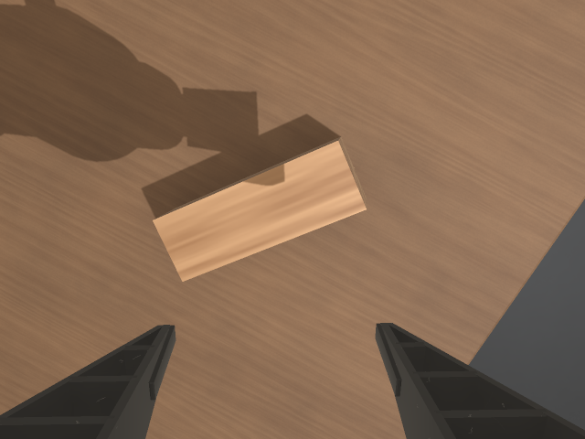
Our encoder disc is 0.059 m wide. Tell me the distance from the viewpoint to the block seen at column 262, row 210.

About 0.265 m.

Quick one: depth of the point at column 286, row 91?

About 0.284 m.

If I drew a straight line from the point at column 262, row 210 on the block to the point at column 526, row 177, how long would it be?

About 0.151 m.

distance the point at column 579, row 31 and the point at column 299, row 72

About 0.15 m.

